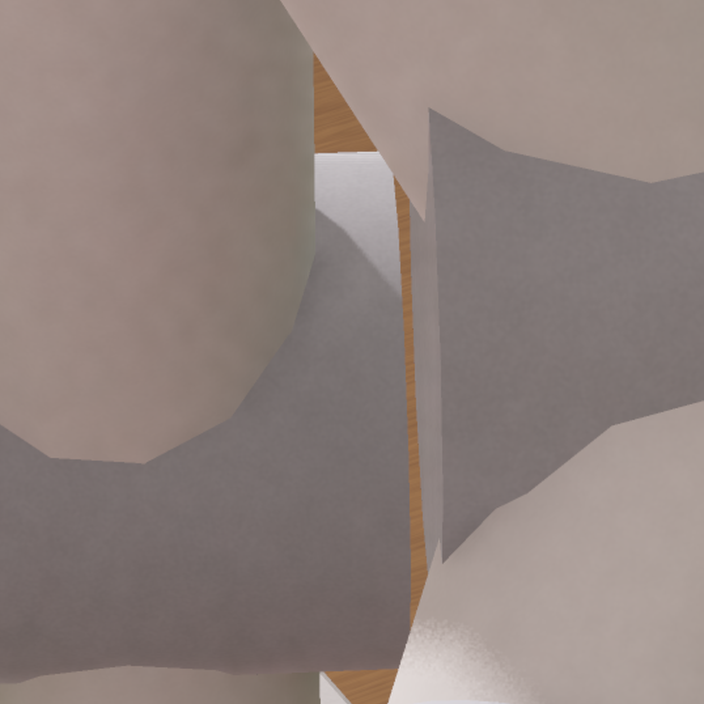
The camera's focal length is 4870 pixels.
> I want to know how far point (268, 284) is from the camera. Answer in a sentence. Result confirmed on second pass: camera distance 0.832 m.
The depth of point (268, 284) is 0.832 m.
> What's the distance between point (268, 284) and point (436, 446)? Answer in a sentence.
Measured in 3D, the distance from point (268, 284) to point (436, 446) is 0.124 m.
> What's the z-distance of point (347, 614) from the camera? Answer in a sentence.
Point (347, 614) is at a depth of 0.864 m.
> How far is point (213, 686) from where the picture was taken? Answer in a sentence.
The range from the camera to point (213, 686) is 0.887 m.
